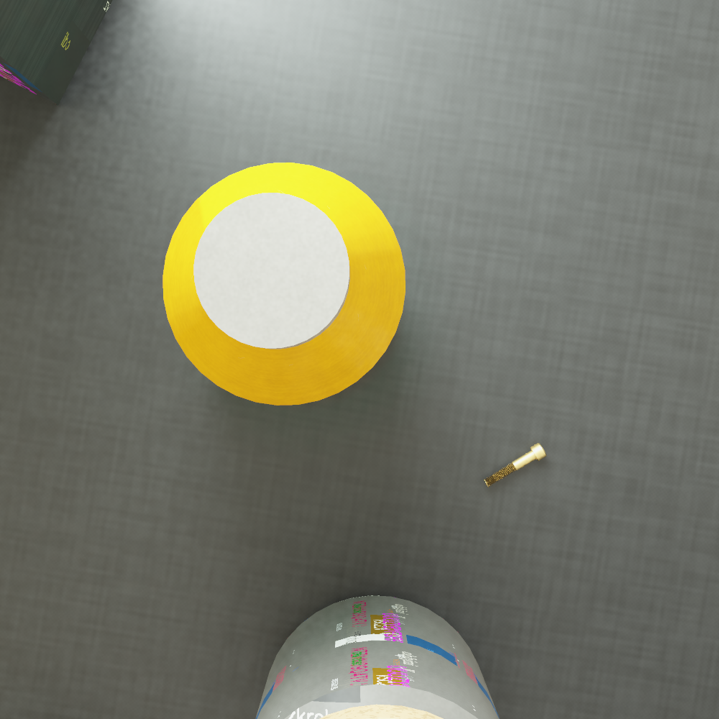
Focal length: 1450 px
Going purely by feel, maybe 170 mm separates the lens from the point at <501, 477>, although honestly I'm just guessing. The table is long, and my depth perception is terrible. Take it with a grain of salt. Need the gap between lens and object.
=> 426 mm
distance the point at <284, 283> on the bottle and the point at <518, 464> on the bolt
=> 165 mm
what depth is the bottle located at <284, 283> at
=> 278 mm
